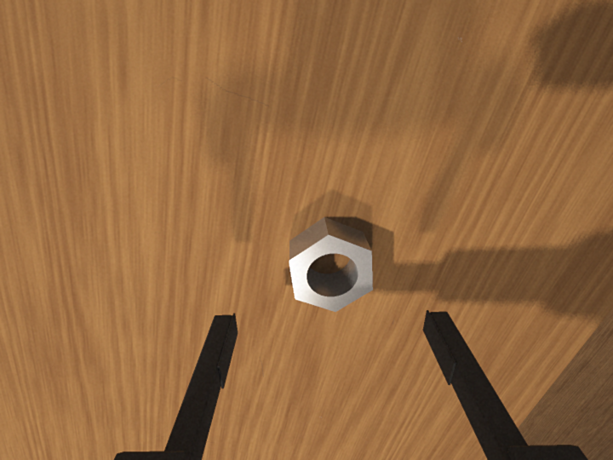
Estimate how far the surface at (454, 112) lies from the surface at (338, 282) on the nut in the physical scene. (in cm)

Approximately 9.7 cm.

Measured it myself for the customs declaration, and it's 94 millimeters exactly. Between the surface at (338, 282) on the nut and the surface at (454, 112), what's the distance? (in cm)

It comes to 9.4 cm.

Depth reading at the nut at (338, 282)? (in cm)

The camera is 16.3 cm from the nut at (338, 282).

